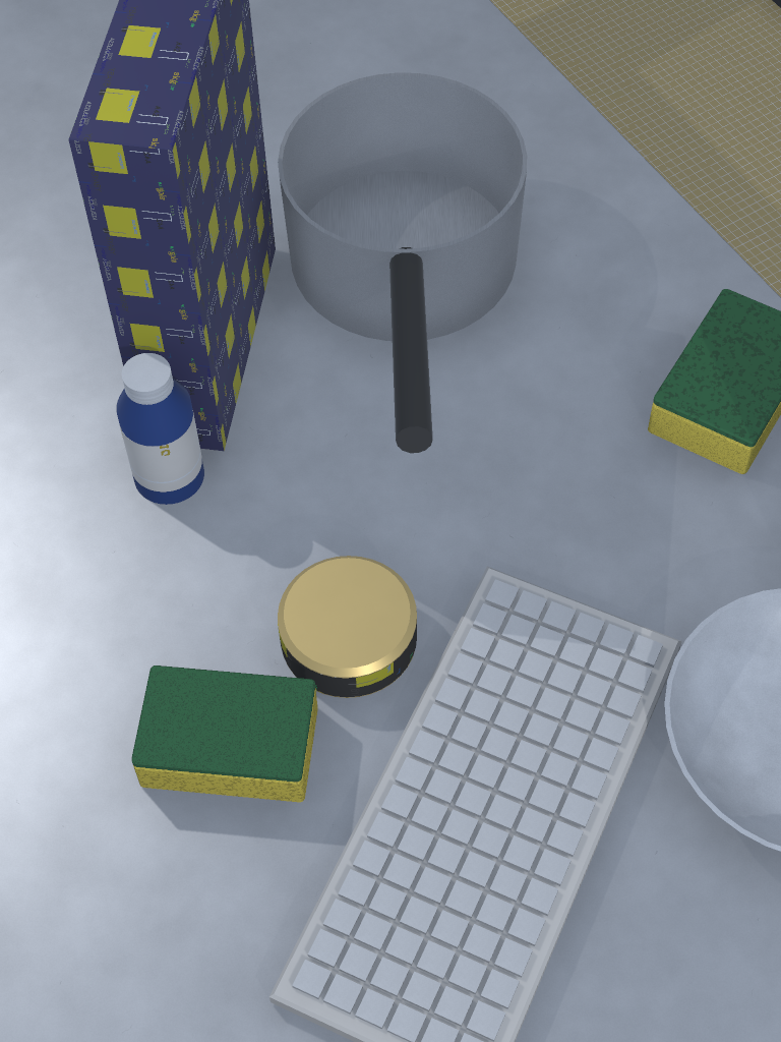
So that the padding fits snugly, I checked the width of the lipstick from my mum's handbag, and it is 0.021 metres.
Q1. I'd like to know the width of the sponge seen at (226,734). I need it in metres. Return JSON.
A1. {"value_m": 0.071}

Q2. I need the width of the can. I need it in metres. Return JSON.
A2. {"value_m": 0.084}

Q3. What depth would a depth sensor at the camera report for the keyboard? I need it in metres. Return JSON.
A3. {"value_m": 0.944}

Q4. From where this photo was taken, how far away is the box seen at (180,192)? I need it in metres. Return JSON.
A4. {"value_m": 0.901}

